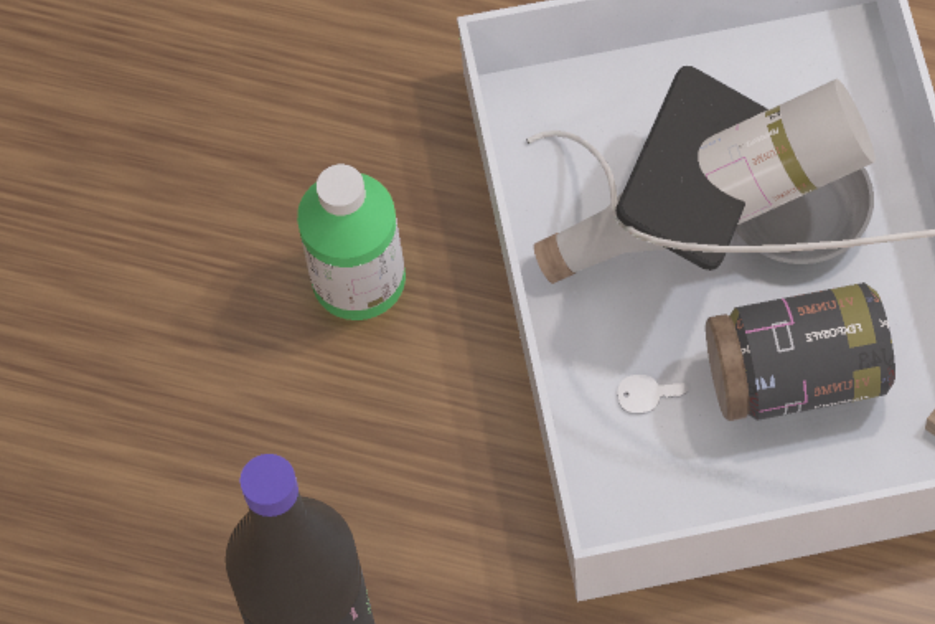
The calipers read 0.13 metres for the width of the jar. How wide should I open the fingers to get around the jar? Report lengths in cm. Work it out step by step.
Actual span ≈ 13.0 cm (as stated)
No estimate is needed, so the answer is 13.0 cm.
